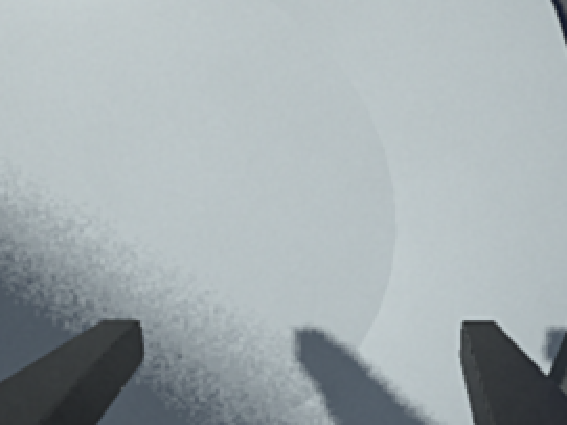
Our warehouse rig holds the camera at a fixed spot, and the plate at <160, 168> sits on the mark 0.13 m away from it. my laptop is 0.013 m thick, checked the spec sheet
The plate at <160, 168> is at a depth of 0.13 m.
